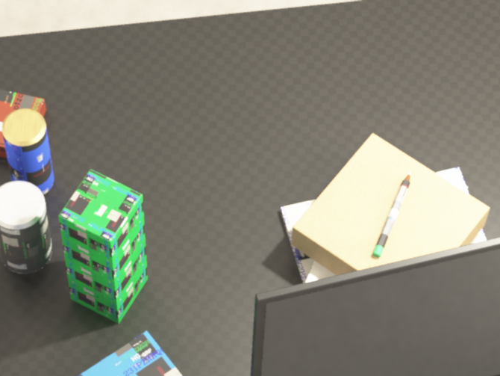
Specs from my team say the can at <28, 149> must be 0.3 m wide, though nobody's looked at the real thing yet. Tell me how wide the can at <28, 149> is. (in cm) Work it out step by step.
Depth ≈ 211.9 cm
Edges: (6, 156), (48, 148)
Size in pixels = √((48 − 6)² + (156 − 148)²) = 43 px
Focal length ≈ 1740 px
Actual size = depth × size in pixels / focal length = 211.9 × 43 / 1740 = 5.2 cm
